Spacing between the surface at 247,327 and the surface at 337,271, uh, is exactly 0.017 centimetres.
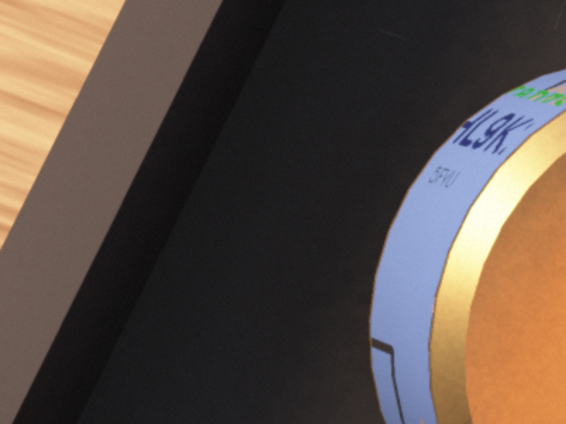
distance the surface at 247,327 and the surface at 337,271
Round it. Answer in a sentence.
0.017 centimetres can't be right. It looks like about 2 centimetres.

